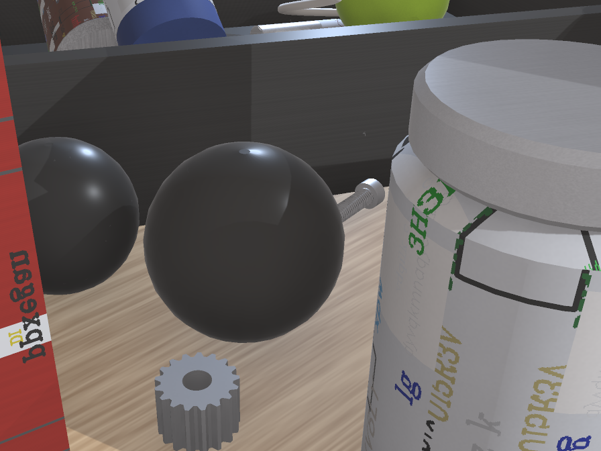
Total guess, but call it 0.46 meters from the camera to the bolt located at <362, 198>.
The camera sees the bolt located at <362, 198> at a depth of 0.34 meters.
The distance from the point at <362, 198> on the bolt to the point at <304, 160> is 0.03 meters.
